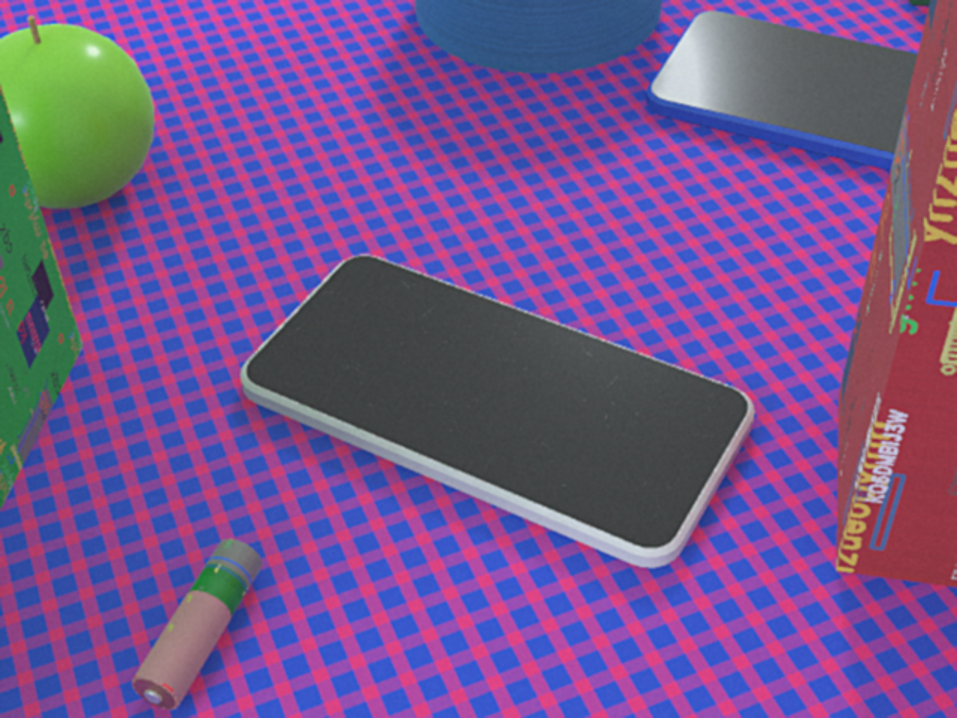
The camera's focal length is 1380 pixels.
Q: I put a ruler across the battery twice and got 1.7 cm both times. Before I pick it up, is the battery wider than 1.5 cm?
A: Yes
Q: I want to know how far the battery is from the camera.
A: 47.3 cm
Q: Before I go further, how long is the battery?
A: 6.5 cm
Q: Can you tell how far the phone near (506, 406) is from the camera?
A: 55.1 cm
